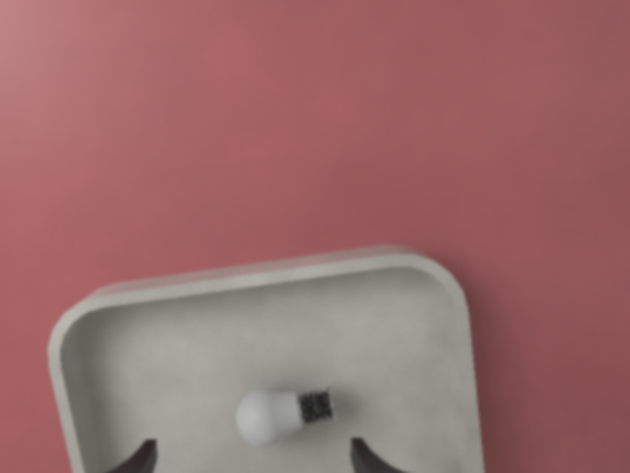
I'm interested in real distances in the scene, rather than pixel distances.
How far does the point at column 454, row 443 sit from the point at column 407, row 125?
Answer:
roughly 16.4 cm
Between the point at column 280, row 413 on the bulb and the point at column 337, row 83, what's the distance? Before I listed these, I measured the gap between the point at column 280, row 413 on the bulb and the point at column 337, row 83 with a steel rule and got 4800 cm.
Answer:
Roughly 15.8 cm. The 4800 cm figure must have the wrong number or unit.
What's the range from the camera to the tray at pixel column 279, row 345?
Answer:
roughly 26.8 cm
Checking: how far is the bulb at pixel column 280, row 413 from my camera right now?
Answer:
roughly 25 cm
